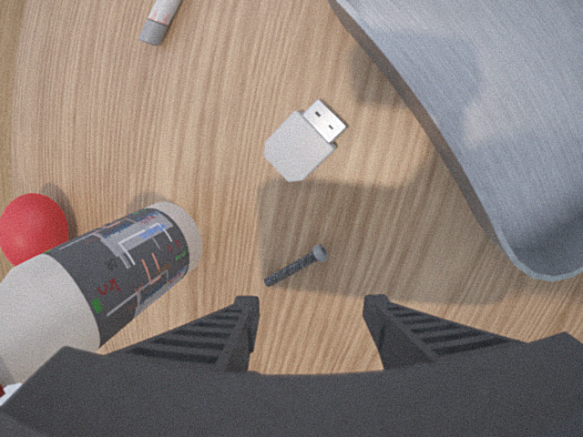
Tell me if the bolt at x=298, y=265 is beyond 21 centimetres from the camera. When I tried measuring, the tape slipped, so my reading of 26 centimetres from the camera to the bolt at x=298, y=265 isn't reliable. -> no
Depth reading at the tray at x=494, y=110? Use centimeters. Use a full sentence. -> The range from the camera to the tray at x=494, y=110 is 11 centimetres.
